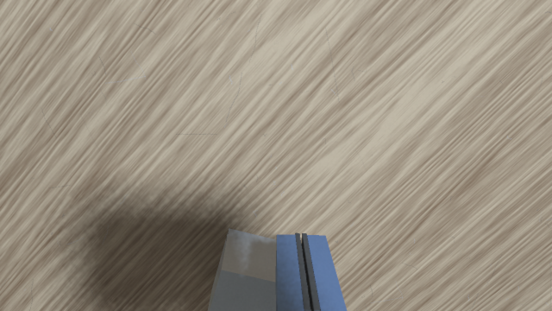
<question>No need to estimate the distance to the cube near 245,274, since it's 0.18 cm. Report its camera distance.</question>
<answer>Roughly 12.7 cm. The 0.18 cm figure must have the wrong number or unit.</answer>
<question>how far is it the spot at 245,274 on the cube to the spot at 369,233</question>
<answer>6.3 cm.</answer>
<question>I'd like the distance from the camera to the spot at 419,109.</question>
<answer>14.3 cm.</answer>
